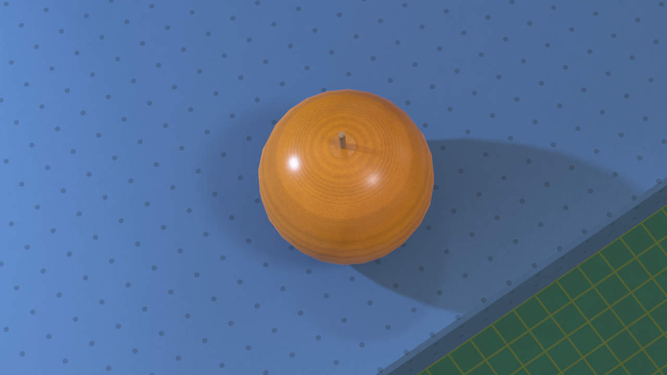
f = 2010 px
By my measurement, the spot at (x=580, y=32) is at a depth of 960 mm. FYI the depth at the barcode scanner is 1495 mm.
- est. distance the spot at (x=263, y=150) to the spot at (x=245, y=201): 49 mm
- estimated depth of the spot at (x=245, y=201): 936 mm
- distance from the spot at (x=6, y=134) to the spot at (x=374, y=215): 198 mm
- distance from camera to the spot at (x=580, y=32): 960 mm
